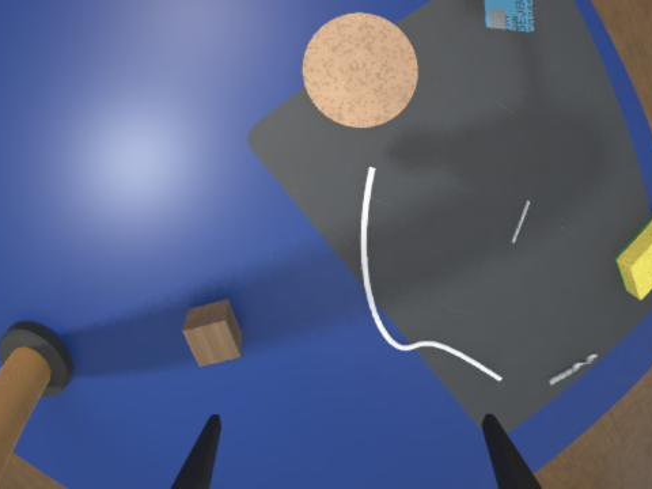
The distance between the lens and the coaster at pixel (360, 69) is 13 in.
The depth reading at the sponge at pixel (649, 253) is 16 in.
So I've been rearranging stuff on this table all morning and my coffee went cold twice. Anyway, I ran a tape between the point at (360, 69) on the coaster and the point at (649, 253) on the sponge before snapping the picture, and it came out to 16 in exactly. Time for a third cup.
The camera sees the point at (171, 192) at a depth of 13 in.
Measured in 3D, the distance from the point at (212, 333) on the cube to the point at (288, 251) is 4 in.
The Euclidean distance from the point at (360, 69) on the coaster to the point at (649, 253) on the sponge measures 16 in.
